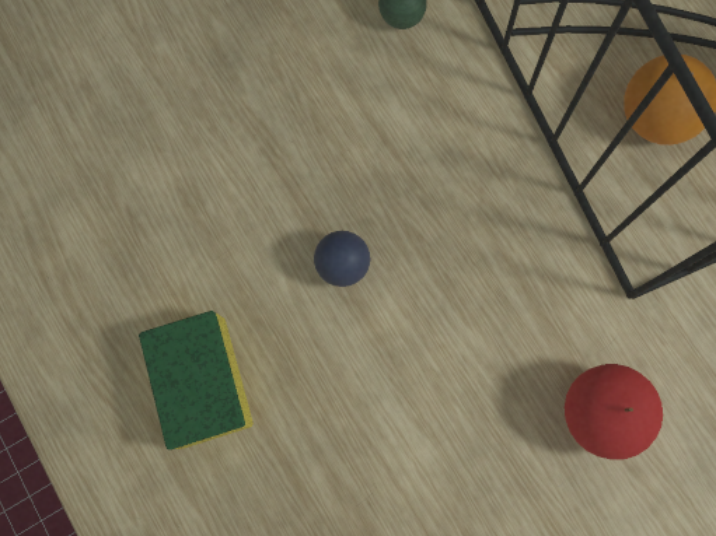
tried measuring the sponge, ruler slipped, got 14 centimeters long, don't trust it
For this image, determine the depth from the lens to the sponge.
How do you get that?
True size ≈ 8.7 cm
Opposite edges: (178, 320), (210, 438)
Size in the image = sqrt((210 - 178)^2 + (438 - 320)^2) = 122 px
Focal length ≈ 710 px
Depth = focal length * true size / size in the image = 710 * 8.7 / 122 = 50.6 cm
